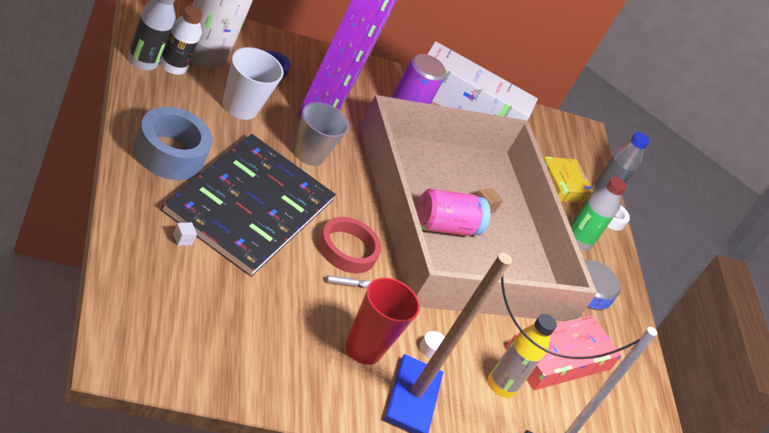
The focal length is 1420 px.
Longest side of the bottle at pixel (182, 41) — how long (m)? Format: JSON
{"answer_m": 0.12}
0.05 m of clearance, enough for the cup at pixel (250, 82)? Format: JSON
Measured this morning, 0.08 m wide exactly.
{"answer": false}
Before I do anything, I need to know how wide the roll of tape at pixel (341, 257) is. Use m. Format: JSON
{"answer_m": 0.1}
